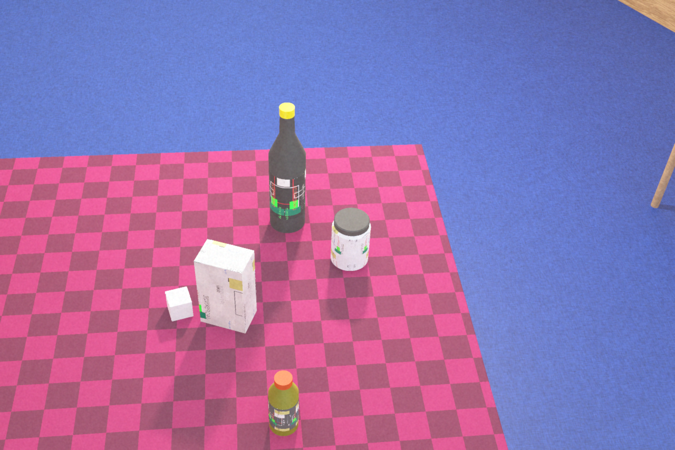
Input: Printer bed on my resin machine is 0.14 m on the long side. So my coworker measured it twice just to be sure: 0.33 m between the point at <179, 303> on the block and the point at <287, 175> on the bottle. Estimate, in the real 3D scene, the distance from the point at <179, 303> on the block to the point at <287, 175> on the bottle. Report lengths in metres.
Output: 0.33
